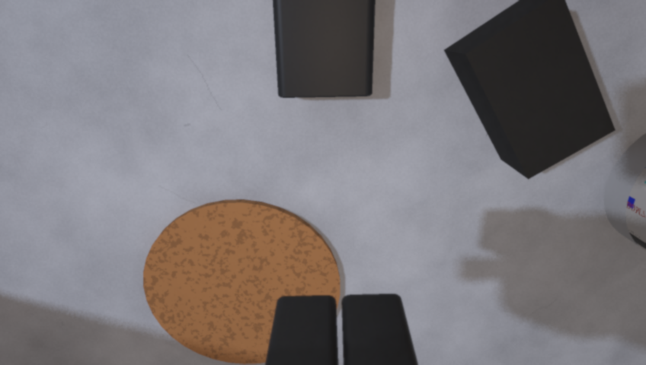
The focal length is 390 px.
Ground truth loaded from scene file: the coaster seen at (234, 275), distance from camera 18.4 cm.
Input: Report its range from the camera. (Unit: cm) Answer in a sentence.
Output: The depth is 18.4 cm.
